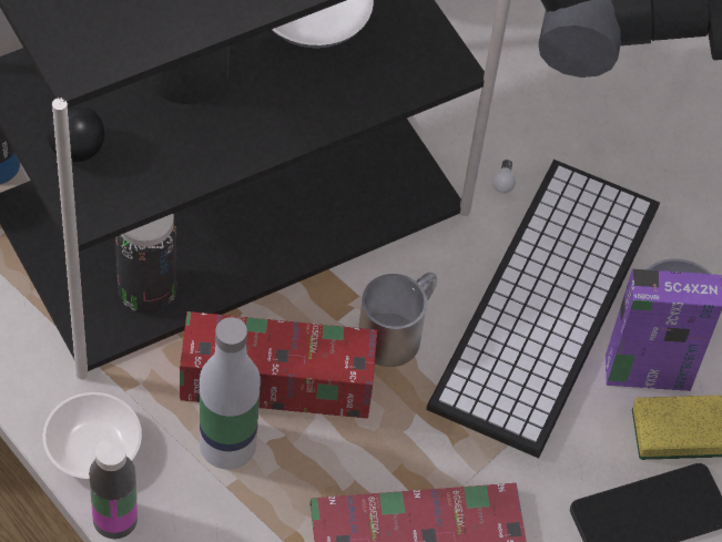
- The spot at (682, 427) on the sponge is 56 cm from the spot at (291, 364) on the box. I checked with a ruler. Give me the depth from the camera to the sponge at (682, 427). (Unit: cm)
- 316 cm
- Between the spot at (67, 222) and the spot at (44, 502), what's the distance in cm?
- 152 cm
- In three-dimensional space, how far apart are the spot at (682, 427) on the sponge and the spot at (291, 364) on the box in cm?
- 56 cm
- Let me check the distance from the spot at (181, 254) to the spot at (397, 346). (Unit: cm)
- 36 cm
